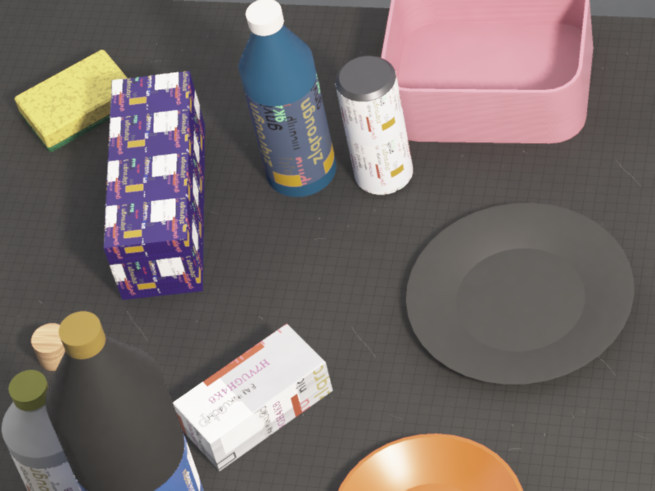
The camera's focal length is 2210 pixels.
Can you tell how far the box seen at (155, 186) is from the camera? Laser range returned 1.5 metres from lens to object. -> 1.5 metres.
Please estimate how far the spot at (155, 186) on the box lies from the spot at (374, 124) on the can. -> 0.15 metres.
